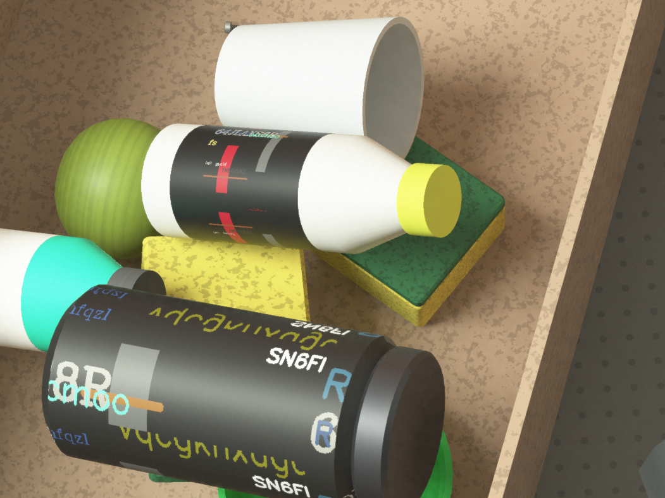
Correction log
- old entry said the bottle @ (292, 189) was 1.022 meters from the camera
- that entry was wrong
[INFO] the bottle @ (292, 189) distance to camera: 1.281 meters
